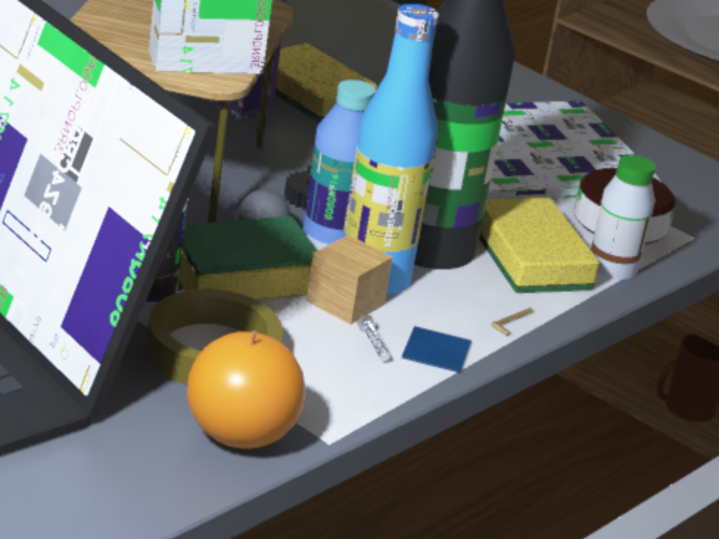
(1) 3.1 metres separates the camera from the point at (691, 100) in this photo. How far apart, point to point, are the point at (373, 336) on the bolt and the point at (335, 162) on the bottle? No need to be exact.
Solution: 0.19 metres
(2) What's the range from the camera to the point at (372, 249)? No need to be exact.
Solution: 1.58 metres
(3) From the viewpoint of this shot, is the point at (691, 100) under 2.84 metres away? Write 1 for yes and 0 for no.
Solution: 0
